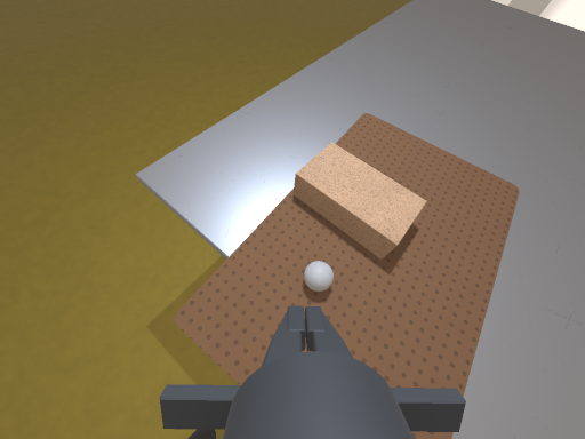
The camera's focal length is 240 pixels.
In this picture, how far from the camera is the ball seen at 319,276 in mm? Roughly 320mm from the viewpoint.
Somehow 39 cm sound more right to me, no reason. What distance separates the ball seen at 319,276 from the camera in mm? Somewhere near 320mm.
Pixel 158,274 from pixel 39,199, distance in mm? That's roughly 890mm.
